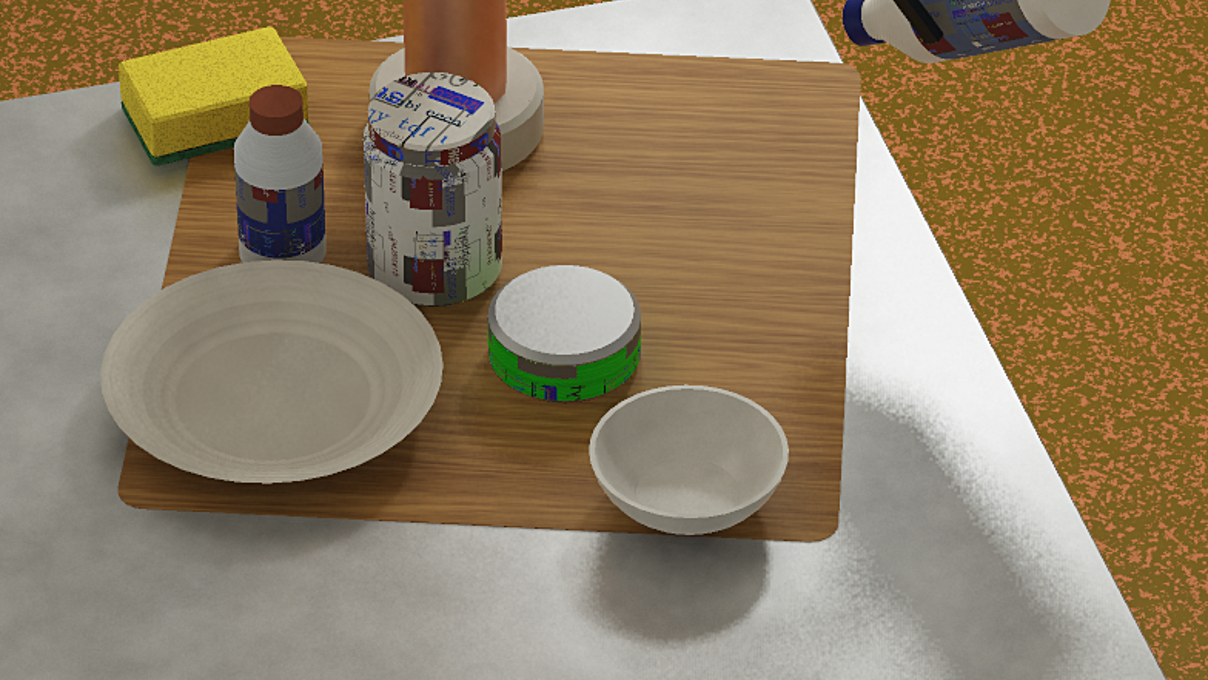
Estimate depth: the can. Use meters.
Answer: 2.77 m.
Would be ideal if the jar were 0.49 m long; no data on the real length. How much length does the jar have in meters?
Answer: 0.13 m.
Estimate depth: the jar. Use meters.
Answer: 2.78 m.
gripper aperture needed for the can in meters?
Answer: 0.08 m.
